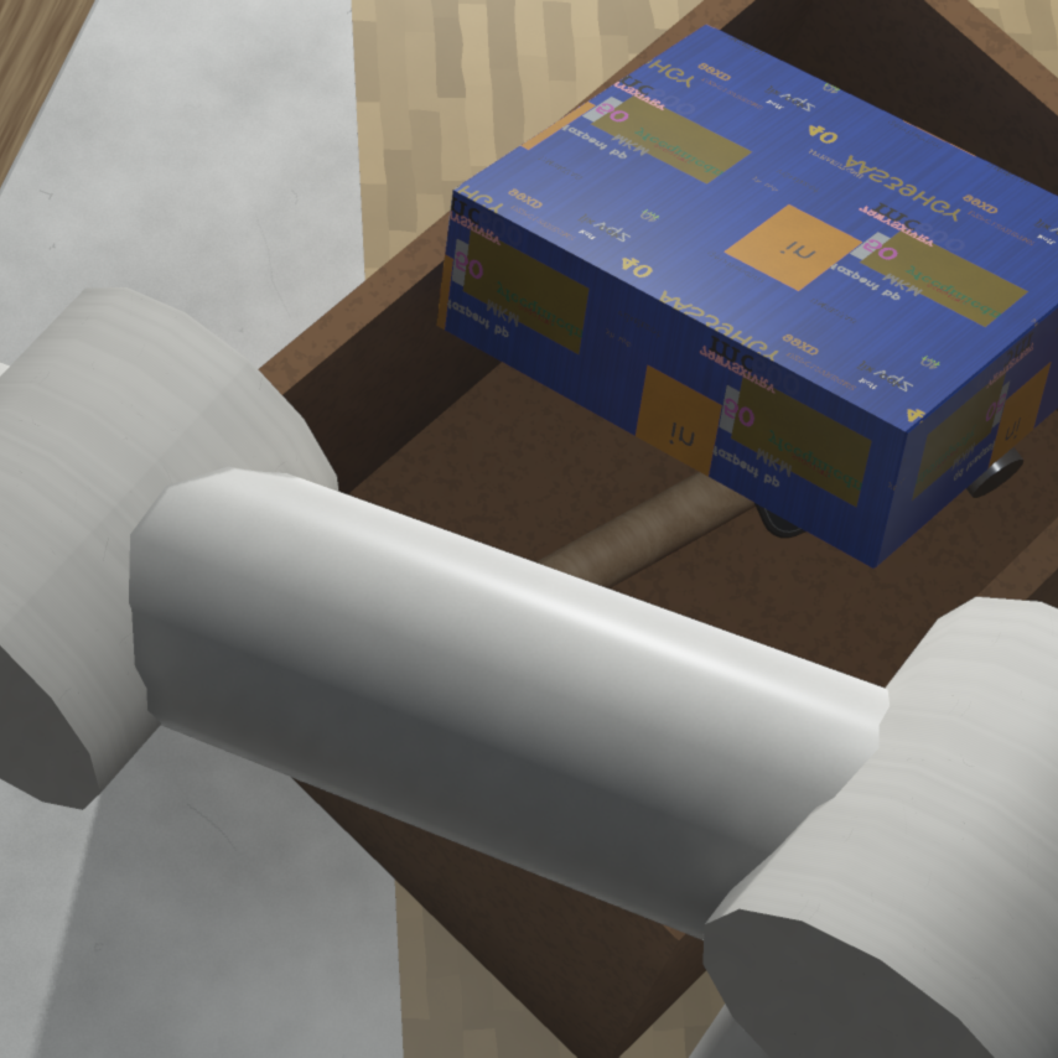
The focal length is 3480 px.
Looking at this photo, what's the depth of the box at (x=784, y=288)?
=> About 1.25 m.
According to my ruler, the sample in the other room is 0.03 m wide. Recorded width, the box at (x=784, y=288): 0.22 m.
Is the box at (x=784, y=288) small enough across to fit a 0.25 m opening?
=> Yes.
